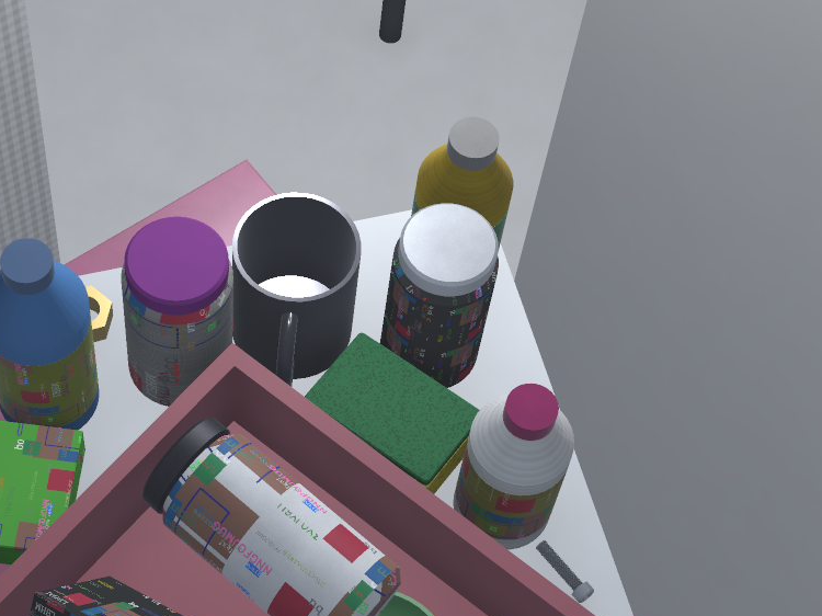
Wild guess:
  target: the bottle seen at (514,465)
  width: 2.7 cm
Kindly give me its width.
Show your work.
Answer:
Distance from the camera ≈ 111.8 cm
Edge pixels: (466, 446), (562, 480)
Size in the image = √((562 - 466)² + (480 - 446)²) = 102 px
Focal length ≈ 1930 px
Actual size = distance from the camera · size in the image / focal length = 111.8 · 102 / 1930 = 5.9 cm
